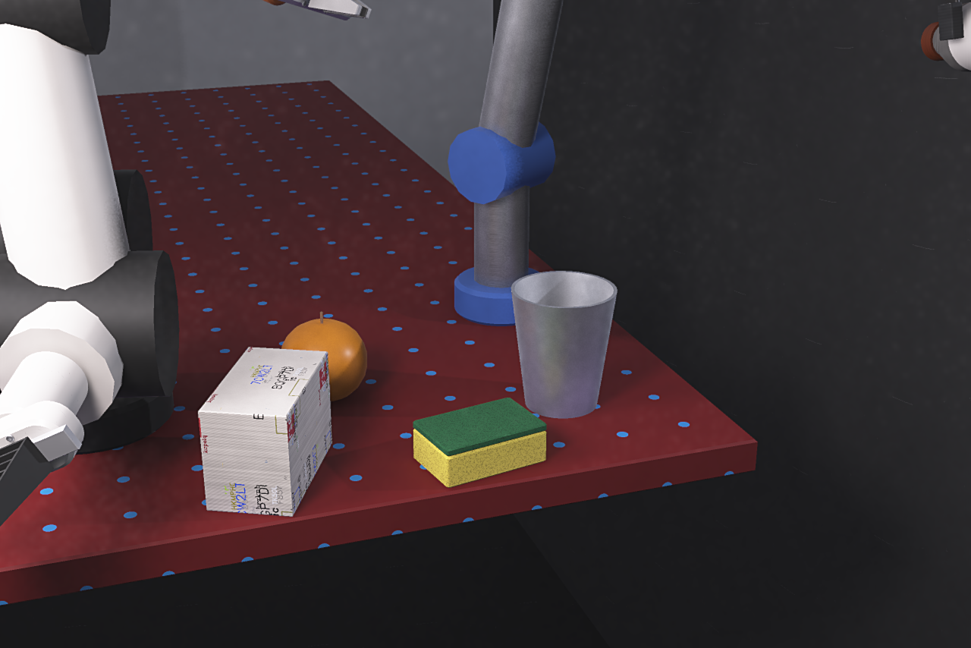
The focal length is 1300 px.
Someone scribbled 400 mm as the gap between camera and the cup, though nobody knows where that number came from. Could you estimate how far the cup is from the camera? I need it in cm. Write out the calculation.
Actual size ≈ 13.0 cm
Edge pixels: (564, 271), (564, 417)
Apparent size = 417 − 271 = 146 px
Depth = focal length × actual size / apparent size = 1300 × 13.0 / 146 = 115.8 cm
